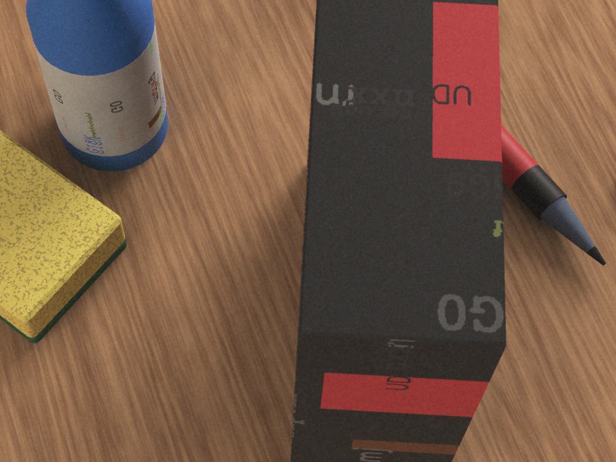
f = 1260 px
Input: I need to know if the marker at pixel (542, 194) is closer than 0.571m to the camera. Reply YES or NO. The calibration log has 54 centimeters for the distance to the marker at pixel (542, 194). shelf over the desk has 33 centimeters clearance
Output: YES
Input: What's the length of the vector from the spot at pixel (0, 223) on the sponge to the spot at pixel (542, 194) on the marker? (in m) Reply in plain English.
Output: Straight-line distance, the spot at pixel (0, 223) on the sponge to the spot at pixel (542, 194) on the marker: 0.229m.
